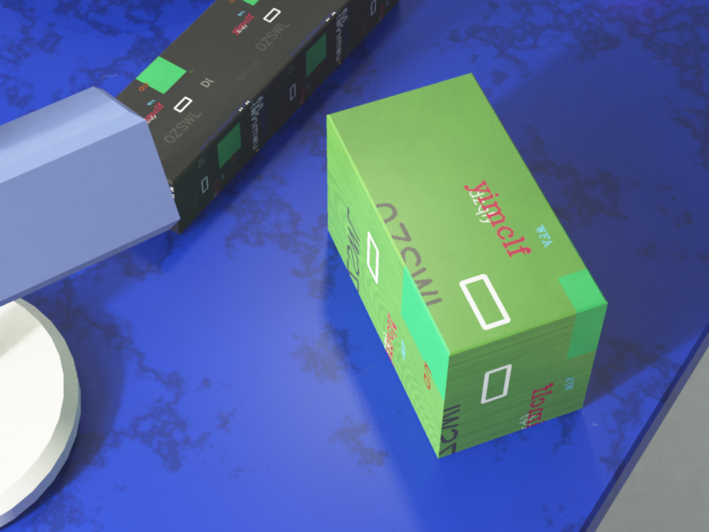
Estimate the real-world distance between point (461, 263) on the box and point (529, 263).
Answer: Approximately 0.025 m.
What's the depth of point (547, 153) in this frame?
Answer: Approximately 0.71 m.
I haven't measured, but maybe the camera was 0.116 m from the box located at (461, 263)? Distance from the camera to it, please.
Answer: Approximately 0.58 m.
